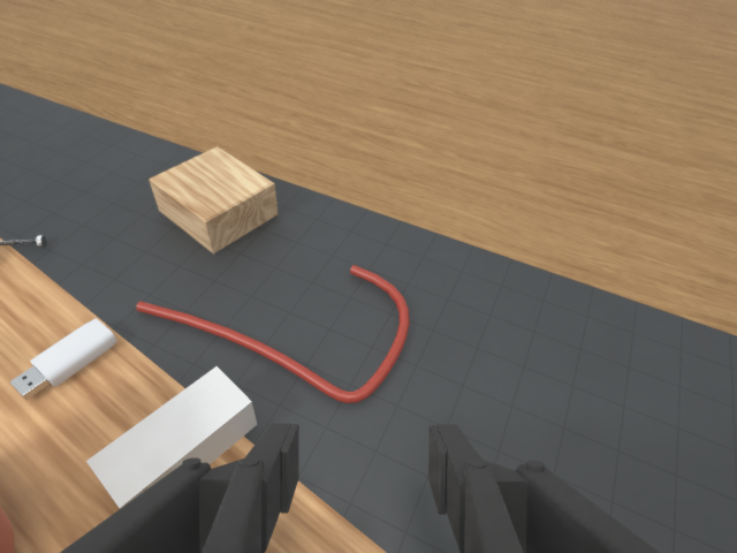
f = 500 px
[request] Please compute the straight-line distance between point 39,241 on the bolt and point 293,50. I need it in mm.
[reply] 2330 millimetres
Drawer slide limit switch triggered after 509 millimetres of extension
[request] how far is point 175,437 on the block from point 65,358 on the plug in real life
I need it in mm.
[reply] 82 millimetres
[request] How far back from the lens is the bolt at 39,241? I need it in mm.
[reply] 304 millimetres
